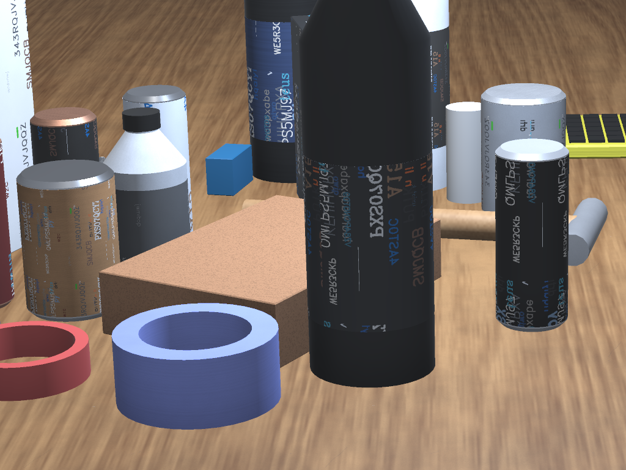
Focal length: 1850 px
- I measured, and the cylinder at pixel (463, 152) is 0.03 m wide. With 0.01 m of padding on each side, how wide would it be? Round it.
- That comes to 0.05 m.
